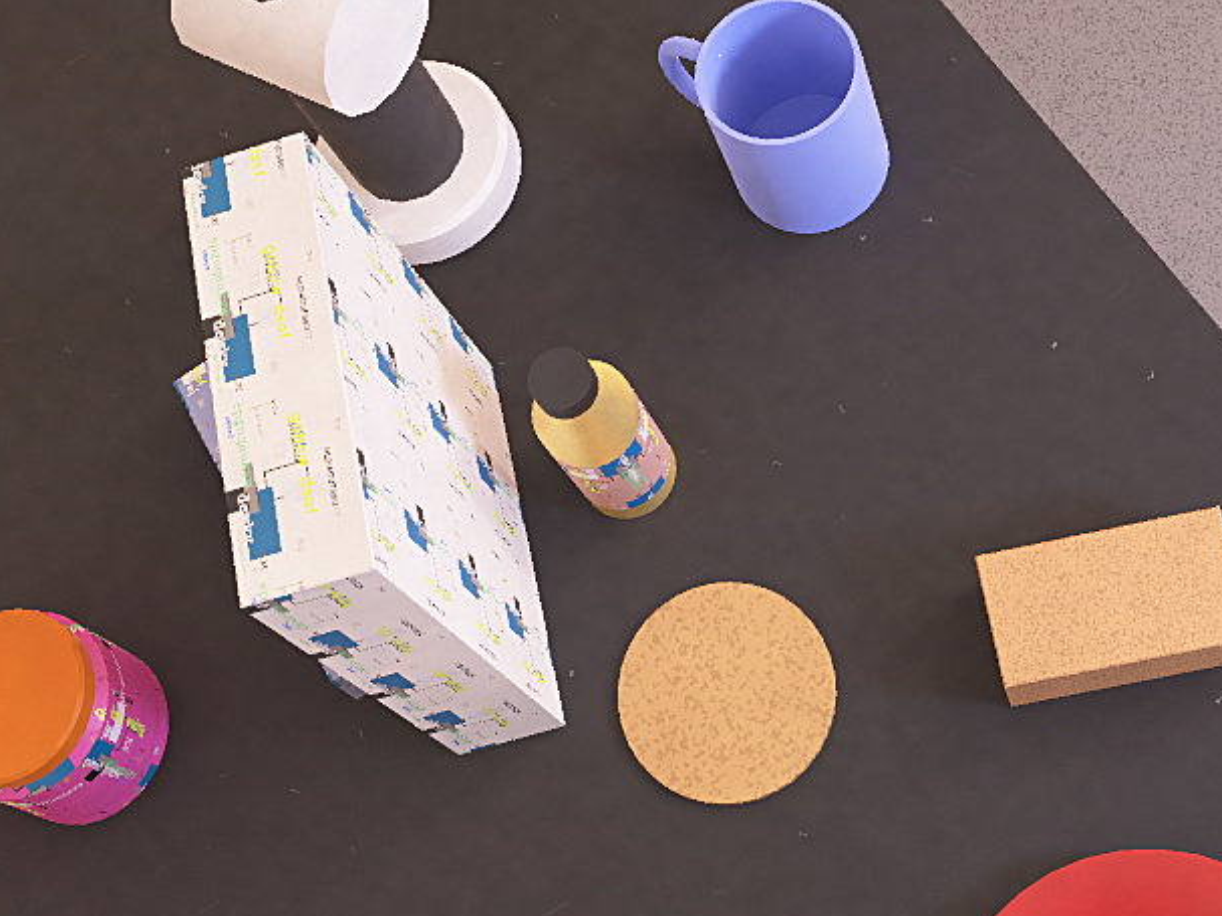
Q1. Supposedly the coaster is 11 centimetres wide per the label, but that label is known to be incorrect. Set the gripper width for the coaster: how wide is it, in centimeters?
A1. Roughly 10.3 centimetres.

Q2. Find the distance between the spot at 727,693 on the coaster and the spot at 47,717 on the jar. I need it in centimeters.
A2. Roughly 31.7 centimetres.

